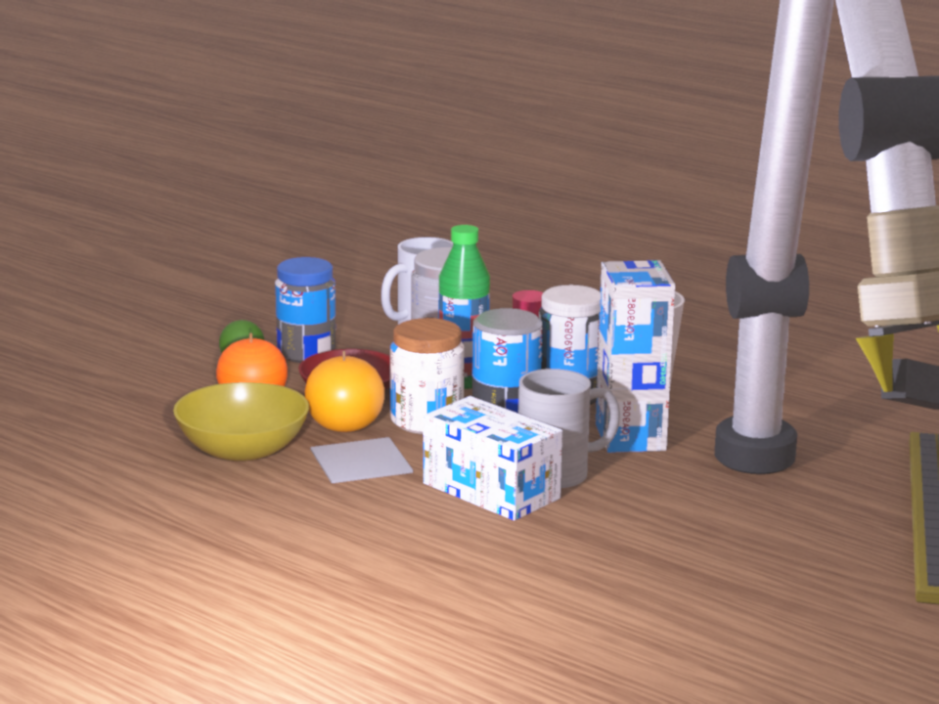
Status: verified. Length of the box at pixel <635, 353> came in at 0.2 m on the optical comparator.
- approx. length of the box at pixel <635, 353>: 0.2 m.
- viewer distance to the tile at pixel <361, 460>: 2.06 m.
